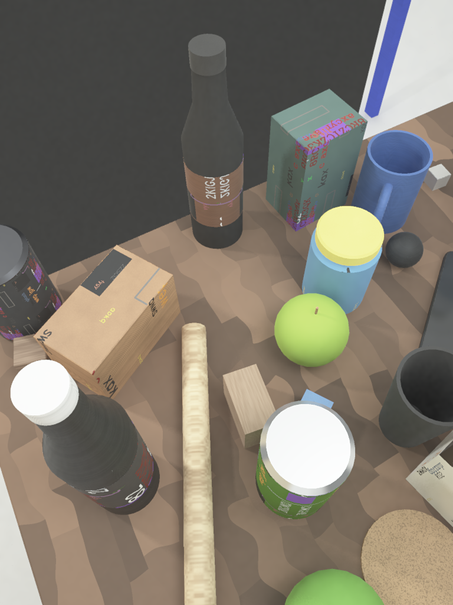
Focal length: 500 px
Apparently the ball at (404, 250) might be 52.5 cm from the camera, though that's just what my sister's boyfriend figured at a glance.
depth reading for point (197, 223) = 55.9 cm.
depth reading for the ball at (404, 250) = 53.6 cm.
